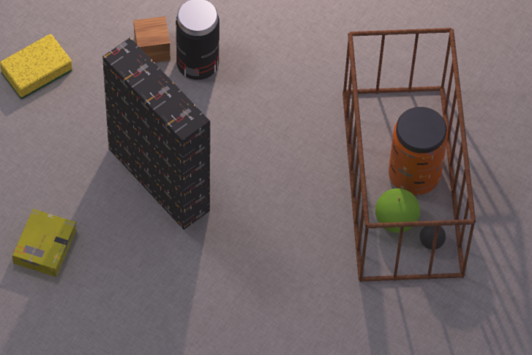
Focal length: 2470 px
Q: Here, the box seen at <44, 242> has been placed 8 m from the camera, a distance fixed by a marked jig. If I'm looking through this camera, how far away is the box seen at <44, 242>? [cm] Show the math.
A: Distance: about 800.0 cm (from the question)
So the depth is 800.0 cm.
